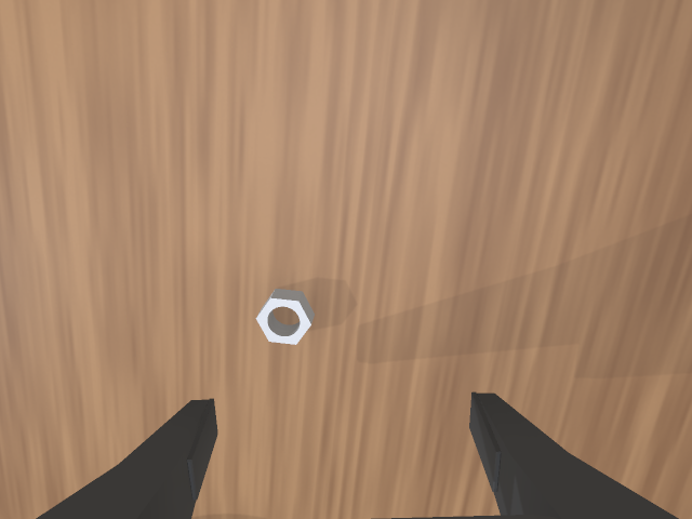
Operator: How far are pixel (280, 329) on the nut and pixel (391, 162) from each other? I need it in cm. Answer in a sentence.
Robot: They're about 5.4 cm apart.
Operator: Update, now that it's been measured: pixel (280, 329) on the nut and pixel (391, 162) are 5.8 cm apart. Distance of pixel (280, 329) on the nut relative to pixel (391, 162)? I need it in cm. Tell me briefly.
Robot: Using the given value, 5.8 cm.
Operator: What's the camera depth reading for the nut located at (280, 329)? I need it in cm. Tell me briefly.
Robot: 16.3 cm from the camera.
